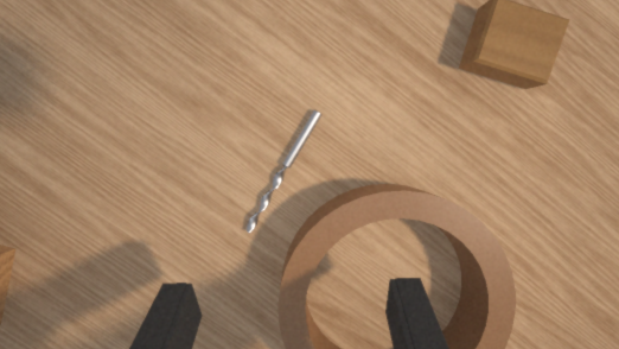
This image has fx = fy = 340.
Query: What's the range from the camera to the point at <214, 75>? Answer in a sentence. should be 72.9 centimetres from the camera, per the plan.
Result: The point at <214, 75> sits 15.3 centimetres from the camera.
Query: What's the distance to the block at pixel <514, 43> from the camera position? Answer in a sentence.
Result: The camera is separated from the block at pixel <514, 43> by 13.9 centimetres.
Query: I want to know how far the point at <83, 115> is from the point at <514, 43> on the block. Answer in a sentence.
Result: The segment joining the point at <514, 43> on the block and the point at <83, 115> has a length of 18.7 centimetres.
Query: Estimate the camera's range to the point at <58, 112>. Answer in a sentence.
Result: The point at <58, 112> is at a depth of 15.3 centimetres.
